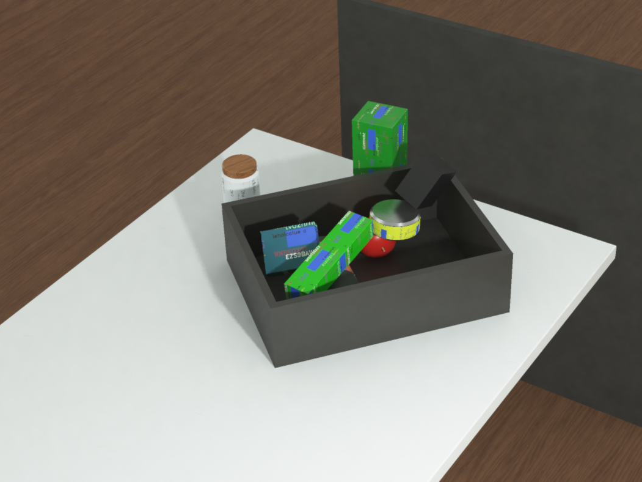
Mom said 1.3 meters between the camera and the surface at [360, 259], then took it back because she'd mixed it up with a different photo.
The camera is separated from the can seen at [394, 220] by 2.2 meters.
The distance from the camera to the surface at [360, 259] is 2.3 meters.
